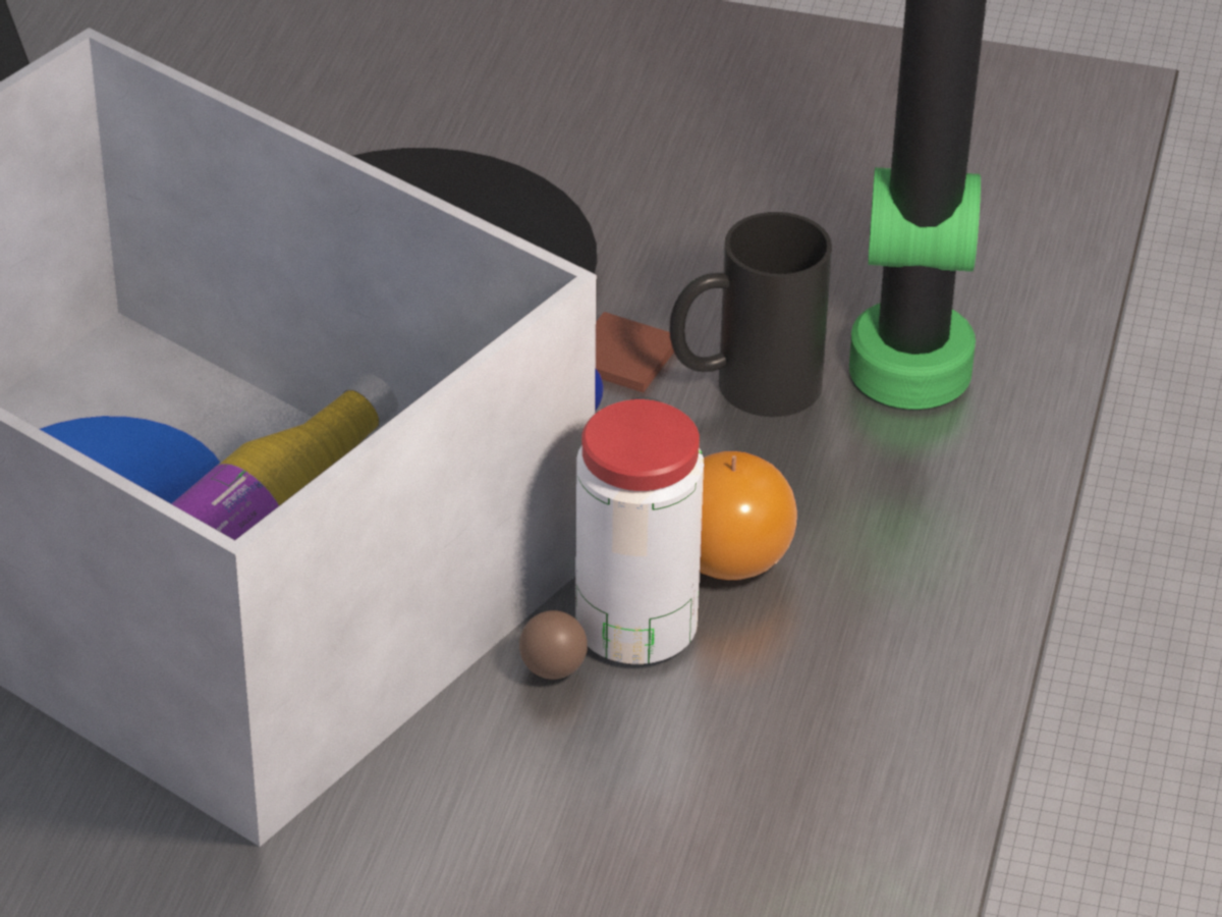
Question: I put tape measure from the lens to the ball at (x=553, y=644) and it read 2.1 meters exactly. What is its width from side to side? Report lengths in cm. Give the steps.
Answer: Depth = 210.0 cm (given)
Edges: (523, 660), (583, 630)
Apparent size = √((583 − 523)² + (660 − 630)²) = 67 px
Focal length ≈ 3380 px
Real size = depth × apparent size ÷ focal length = 210.0 × 67 ÷ 3380 = 4.2 cm
